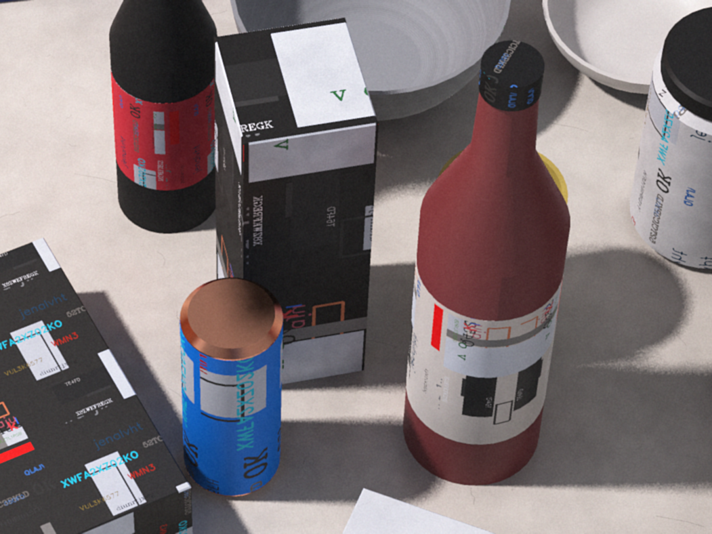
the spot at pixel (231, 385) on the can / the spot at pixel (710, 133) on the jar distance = 0.31 metres
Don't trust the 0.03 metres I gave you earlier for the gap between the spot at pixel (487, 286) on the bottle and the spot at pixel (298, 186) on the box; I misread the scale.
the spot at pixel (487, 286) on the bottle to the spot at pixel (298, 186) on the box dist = 0.12 metres
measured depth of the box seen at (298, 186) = 1.42 metres
